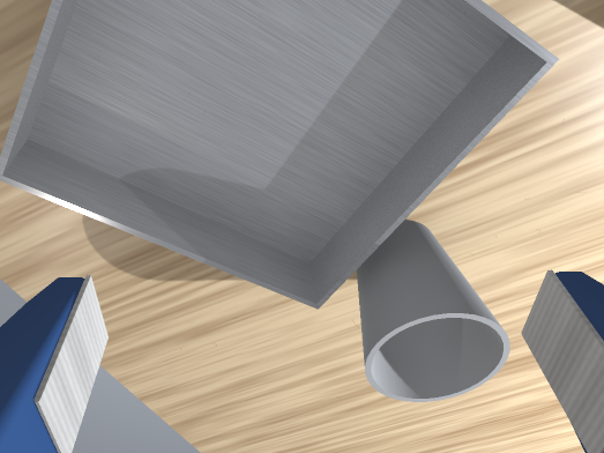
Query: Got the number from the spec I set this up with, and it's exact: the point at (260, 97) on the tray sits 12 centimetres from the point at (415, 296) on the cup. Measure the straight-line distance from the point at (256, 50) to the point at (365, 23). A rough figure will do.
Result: roughly 5 centimetres
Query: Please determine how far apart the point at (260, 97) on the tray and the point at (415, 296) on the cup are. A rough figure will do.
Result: 12 centimetres
